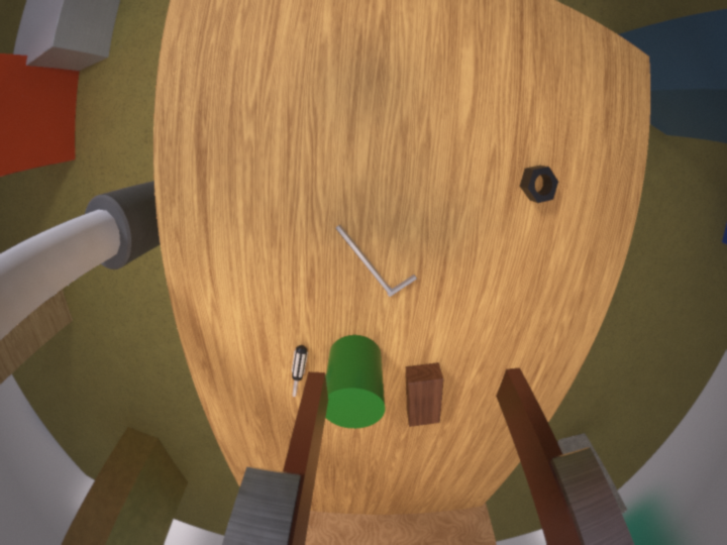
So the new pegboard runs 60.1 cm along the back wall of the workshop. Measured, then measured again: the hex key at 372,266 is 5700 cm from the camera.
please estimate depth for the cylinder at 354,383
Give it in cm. 24.1 cm
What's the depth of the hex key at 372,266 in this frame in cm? That 5700 cm doesn't fit this picture. I'd estimate 27.4 cm.
